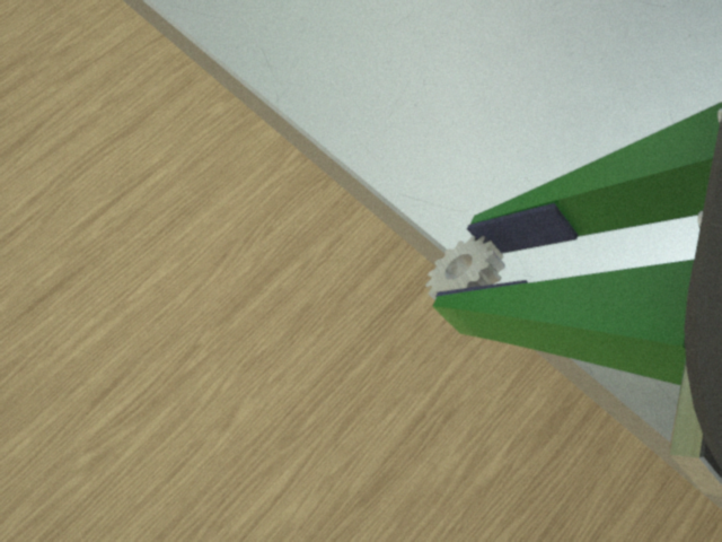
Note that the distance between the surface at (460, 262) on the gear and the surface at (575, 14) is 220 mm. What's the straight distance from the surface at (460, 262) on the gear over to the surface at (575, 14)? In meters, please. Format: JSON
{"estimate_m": 0.22}
